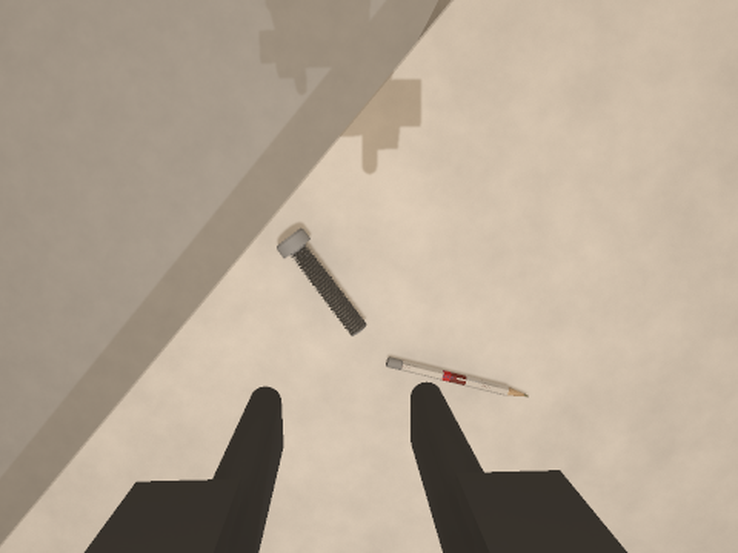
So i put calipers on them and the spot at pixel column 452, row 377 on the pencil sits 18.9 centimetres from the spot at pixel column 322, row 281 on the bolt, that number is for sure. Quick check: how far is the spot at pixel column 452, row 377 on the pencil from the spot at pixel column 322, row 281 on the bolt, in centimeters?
18.9

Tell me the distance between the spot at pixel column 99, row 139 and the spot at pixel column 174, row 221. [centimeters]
30.2

